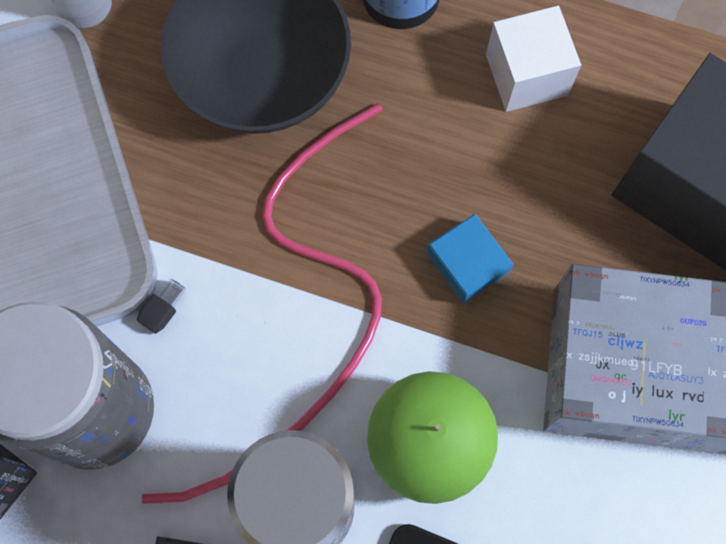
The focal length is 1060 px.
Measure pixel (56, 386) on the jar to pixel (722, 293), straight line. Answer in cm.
39 cm.
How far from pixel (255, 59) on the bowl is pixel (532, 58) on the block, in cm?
19.4 cm.
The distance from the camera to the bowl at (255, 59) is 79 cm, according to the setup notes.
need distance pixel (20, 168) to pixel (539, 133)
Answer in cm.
37.9 cm.
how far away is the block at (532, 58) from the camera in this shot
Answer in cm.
74.2 cm.
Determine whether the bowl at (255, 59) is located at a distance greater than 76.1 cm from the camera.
Yes.
